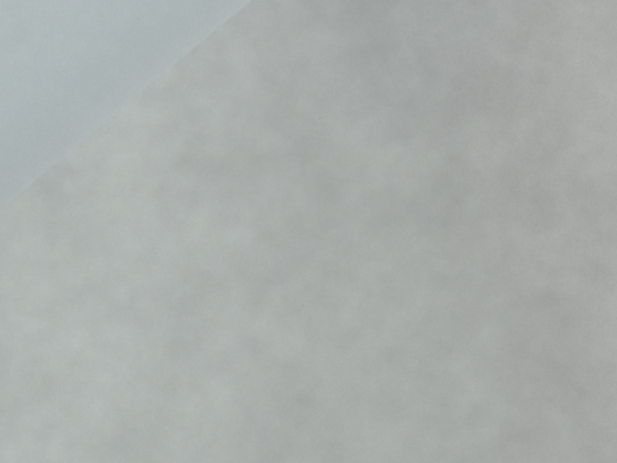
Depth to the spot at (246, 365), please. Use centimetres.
173.7

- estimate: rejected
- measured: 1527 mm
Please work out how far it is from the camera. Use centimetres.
152.7

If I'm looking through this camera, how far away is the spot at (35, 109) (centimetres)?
52.4

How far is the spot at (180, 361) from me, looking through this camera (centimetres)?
152.9

